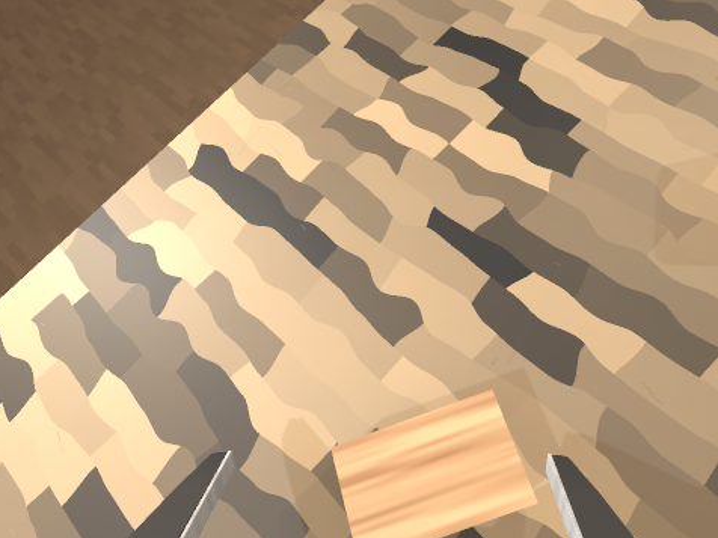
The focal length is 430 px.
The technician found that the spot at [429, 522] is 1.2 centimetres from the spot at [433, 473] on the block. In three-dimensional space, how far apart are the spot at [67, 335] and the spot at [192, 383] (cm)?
6.5 centimetres
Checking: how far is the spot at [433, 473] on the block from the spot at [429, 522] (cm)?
1.2 centimetres
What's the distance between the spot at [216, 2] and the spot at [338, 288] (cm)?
199.8 centimetres
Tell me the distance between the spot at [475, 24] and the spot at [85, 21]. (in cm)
226.2 centimetres
